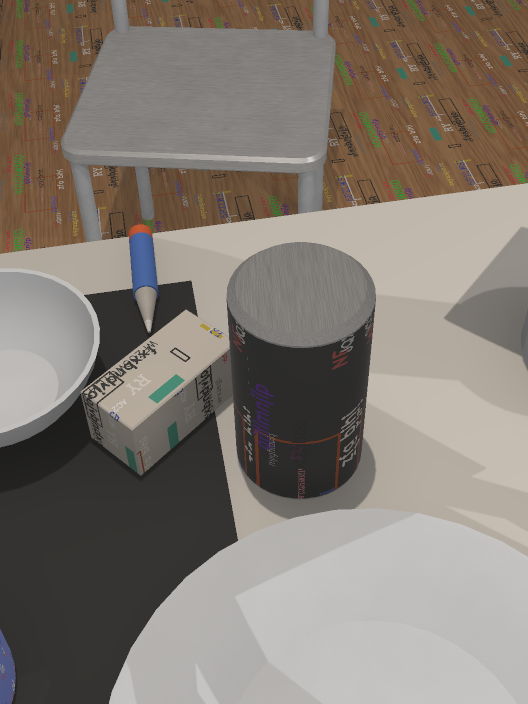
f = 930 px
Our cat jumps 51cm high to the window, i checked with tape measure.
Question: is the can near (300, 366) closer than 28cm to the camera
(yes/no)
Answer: No.

